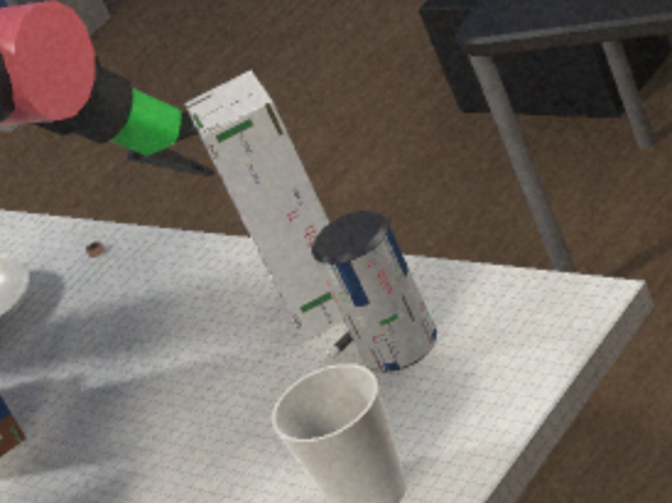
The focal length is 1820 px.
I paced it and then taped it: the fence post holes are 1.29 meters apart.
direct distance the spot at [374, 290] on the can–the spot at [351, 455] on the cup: 0.18 meters.
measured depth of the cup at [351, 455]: 1.32 meters.
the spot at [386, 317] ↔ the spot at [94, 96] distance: 0.31 meters.
